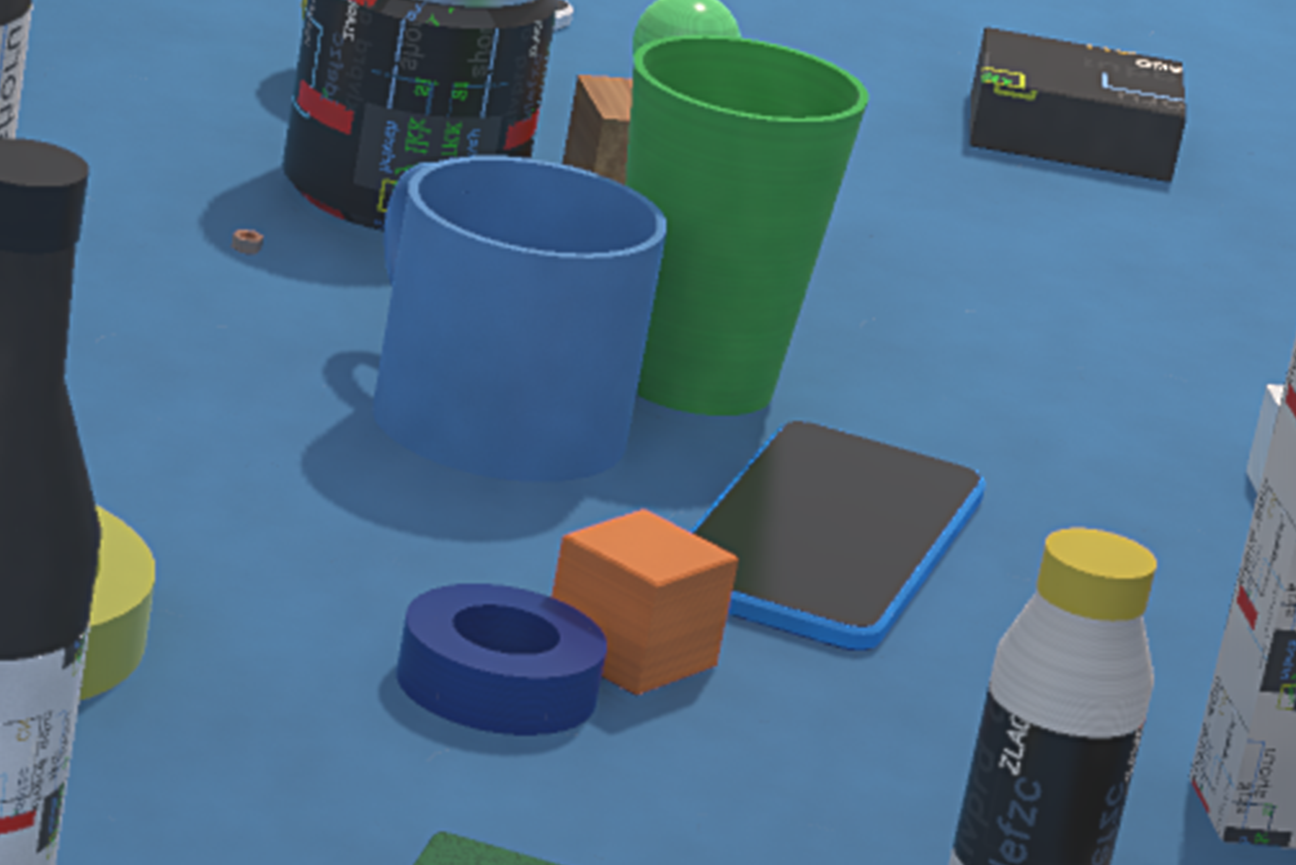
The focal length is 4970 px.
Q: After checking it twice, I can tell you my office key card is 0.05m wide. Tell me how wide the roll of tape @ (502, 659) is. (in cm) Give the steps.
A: Distance from the camera ~ 144.0 cm
Edges: (401, 641), (599, 677)
Apparent size = sqrt((599 - 401)**2 + (677 - 641)**2) = 201 px
True size = distance from the camera * apparent size / focal length = 144.0 * 201 / 4970 = 5.8 cm
